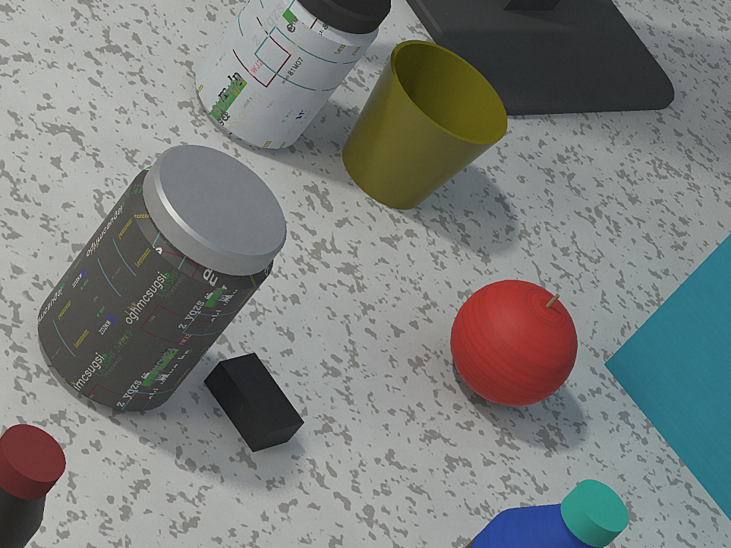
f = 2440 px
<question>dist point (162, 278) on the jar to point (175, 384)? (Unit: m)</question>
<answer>0.083 metres</answer>
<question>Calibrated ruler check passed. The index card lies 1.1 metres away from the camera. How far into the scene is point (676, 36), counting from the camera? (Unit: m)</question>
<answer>1.866 metres</answer>
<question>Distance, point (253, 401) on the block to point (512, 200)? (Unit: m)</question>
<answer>0.36 metres</answer>
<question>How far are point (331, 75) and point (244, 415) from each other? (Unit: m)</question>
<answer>0.244 metres</answer>
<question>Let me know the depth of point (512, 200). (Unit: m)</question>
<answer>1.58 metres</answer>
